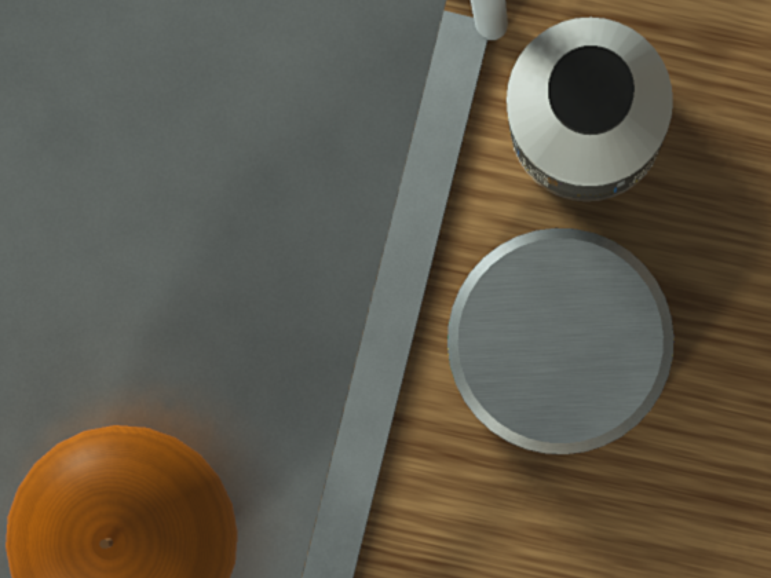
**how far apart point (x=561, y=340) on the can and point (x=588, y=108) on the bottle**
about 0.4 feet

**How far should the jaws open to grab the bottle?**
about 0.2 feet

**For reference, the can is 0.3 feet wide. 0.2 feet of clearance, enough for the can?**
no

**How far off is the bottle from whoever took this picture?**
about 4.3 feet

